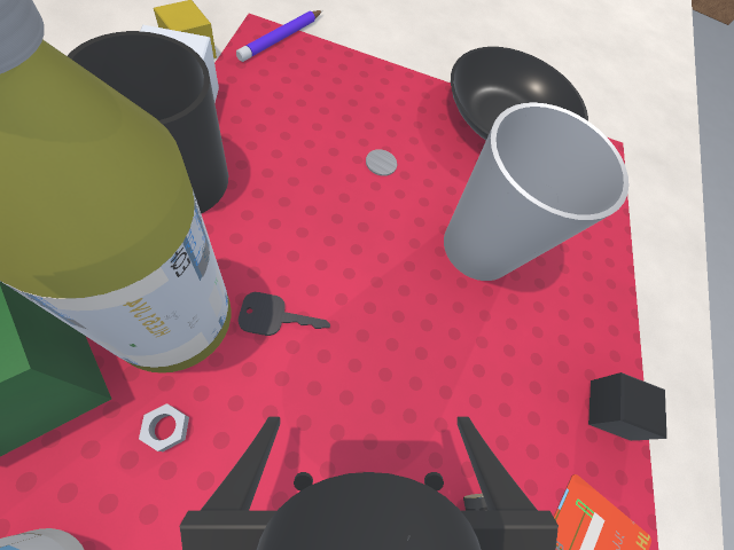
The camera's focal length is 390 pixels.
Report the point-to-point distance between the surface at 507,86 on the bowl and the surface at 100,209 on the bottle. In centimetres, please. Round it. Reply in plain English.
37 cm or so.
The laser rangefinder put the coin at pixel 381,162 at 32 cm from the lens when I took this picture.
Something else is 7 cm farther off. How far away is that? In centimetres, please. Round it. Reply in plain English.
That comes to 39 cm.
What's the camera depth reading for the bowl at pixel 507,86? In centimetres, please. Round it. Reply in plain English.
39 cm from the camera.
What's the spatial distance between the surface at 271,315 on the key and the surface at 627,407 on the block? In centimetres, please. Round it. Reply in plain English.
22 cm
